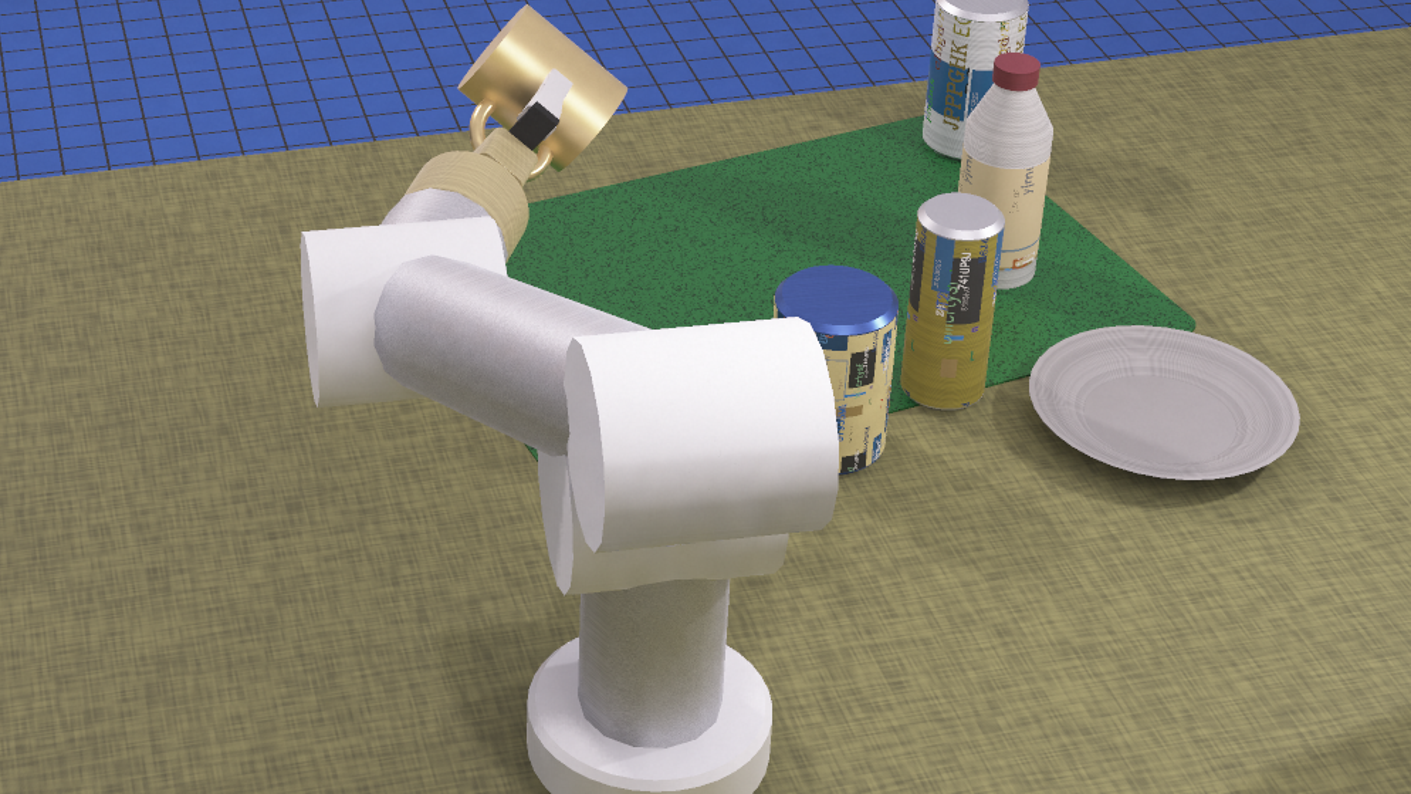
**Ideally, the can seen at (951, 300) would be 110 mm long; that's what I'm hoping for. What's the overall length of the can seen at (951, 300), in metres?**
Maybe 0.14 metres.

